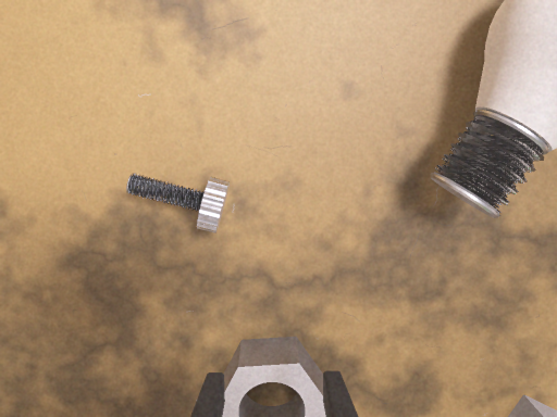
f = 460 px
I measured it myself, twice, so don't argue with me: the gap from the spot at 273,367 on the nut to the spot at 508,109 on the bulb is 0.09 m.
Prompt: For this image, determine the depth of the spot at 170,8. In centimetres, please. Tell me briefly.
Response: 12.3 cm.

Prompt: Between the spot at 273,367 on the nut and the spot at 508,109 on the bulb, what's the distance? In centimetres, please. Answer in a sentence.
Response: It's 9 cm.

